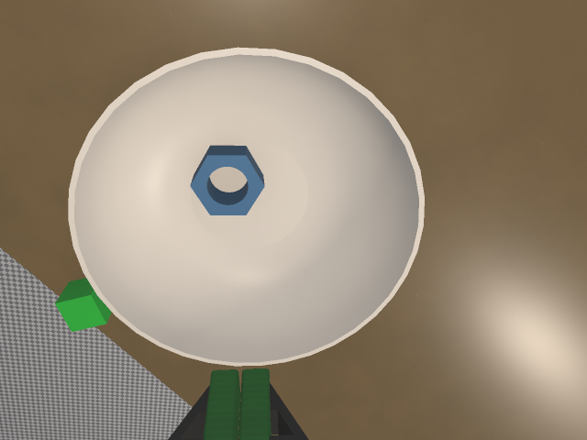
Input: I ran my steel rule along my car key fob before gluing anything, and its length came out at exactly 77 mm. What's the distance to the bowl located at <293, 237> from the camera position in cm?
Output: 29.5 centimeters
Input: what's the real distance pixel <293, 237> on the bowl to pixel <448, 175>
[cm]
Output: 11.3 centimeters
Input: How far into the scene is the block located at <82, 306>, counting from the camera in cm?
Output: 27.8 centimeters
